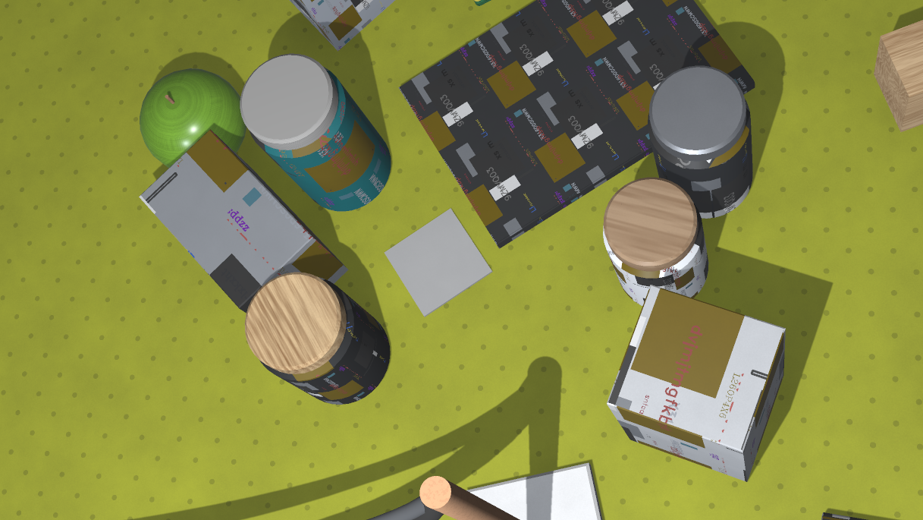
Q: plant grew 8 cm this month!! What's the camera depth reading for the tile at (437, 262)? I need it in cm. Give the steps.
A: Real size ≈ 5.6 cm
Edges: (404, 285), (471, 240)
Size in the image = sqrt((471 - 404)^2 + (285 - 240)^2) = 81 px
Focal length ≈ 1320 px
Distance = focal length * real size / size in the image = 1320 * 5.6 / 81 = 91.3 cm
